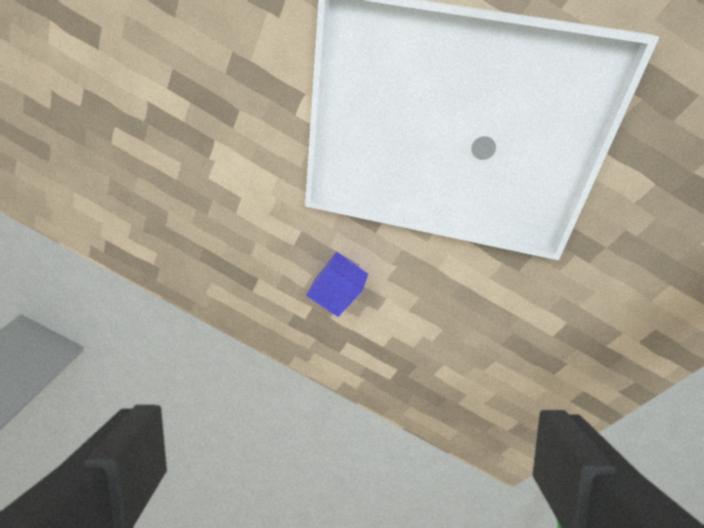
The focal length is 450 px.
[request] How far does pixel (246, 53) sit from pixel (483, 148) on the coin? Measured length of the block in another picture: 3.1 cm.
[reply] They're about 21.1 cm apart.
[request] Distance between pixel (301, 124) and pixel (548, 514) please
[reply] About 221.5 cm apart.
